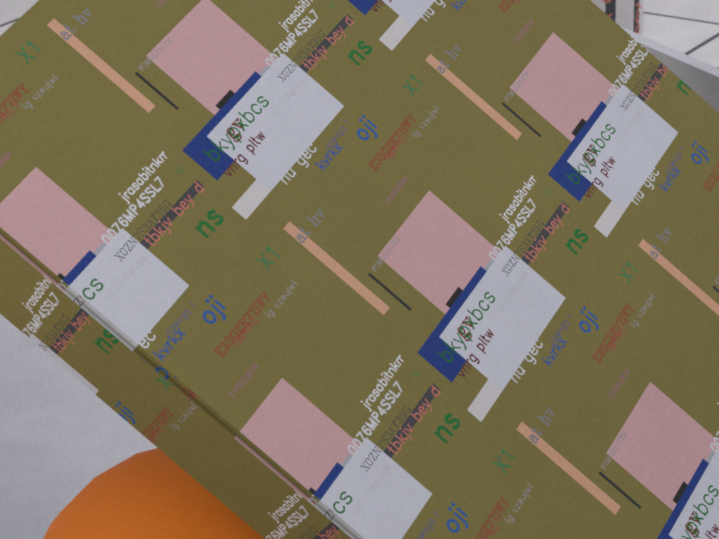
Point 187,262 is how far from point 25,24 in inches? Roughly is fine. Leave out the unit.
2

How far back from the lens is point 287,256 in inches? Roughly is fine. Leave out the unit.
15

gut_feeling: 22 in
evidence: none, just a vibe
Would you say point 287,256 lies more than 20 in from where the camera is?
no

